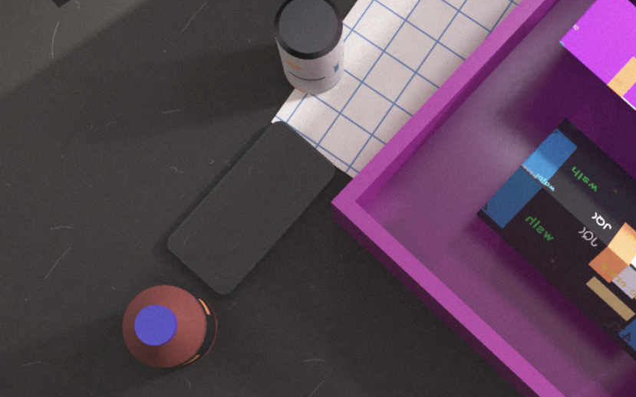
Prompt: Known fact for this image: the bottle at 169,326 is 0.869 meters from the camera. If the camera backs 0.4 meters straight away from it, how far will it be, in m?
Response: 1.269 meters

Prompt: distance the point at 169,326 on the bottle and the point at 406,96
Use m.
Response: 0.293 meters

